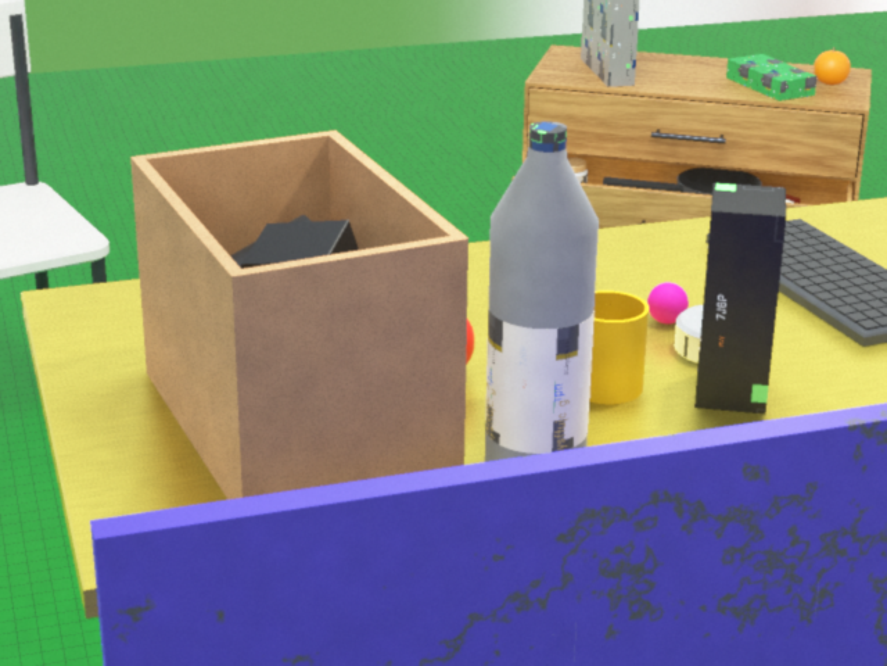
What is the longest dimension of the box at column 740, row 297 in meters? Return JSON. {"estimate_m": 0.21}
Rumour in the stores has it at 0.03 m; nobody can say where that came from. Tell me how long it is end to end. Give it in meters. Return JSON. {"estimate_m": 0.21}
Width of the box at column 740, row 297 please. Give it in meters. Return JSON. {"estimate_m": 0.06}
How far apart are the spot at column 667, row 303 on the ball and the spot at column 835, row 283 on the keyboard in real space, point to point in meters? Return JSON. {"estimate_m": 0.21}
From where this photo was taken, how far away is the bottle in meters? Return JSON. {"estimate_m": 1.34}
